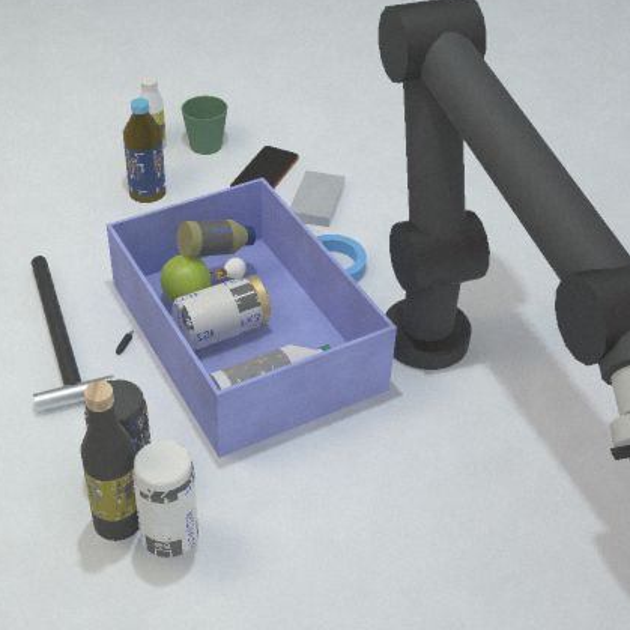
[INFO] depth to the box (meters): 1.7
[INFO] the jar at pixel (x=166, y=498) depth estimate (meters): 1.11
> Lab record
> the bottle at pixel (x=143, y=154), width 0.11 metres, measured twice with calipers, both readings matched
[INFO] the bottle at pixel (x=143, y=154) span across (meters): 0.11
